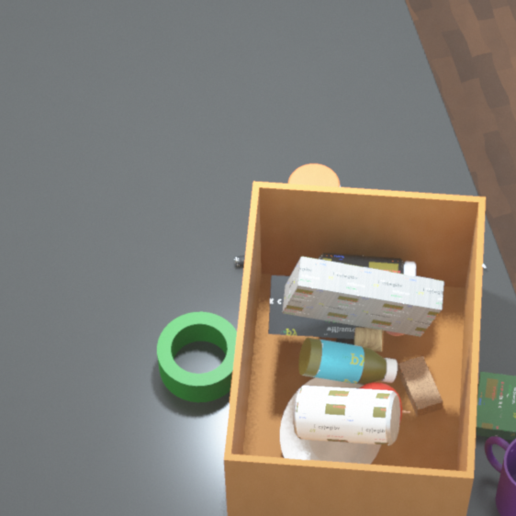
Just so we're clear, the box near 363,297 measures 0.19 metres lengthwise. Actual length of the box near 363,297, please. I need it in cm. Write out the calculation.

True span = 19.0 cm (from the question)
Answer: 19.0 cm
